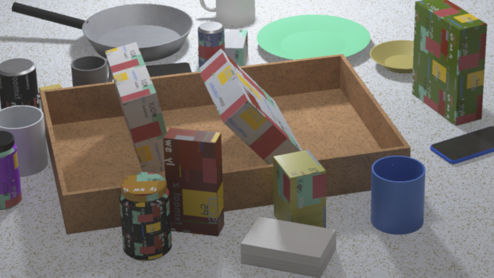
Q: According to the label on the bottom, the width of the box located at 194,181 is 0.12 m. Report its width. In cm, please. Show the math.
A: Physical size = 12.0 cm (from the question)
So the width is 12.0 cm.
